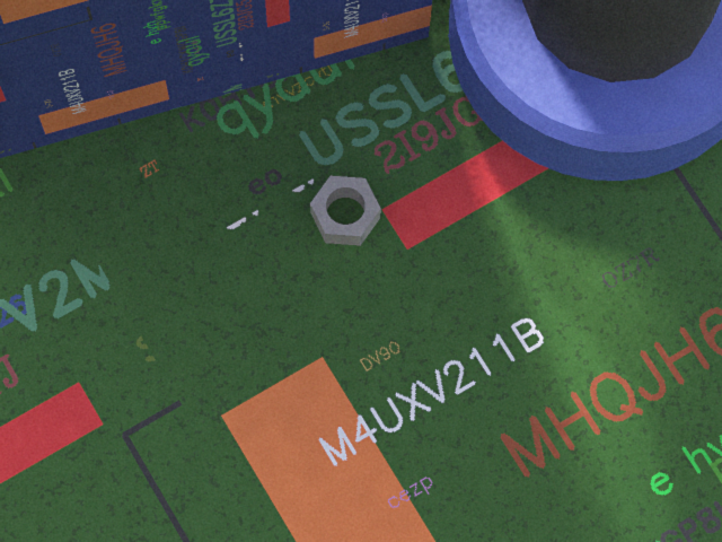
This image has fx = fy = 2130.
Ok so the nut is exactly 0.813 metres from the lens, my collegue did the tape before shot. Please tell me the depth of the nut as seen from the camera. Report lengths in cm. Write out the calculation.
Distance = 81.3 cm, as given
No estimate is needed, so the answer is 81.3 cm.
